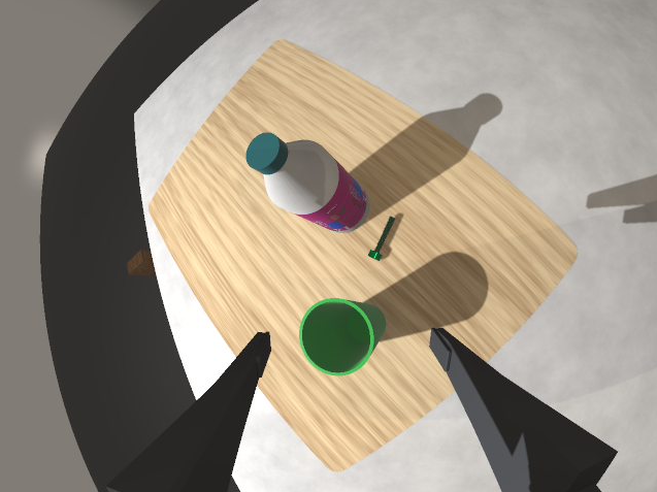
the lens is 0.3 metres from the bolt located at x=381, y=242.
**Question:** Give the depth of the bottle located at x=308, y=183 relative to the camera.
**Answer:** The depth of the bottle located at x=308, y=183 is 0.21 metres.

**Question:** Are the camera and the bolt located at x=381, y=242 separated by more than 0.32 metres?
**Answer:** no

